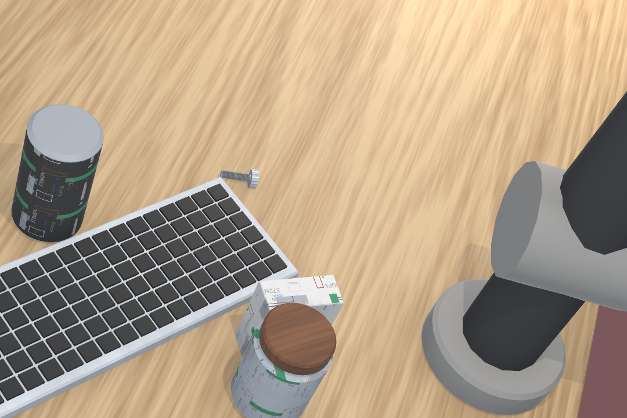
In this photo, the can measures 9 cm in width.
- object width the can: 9 cm.
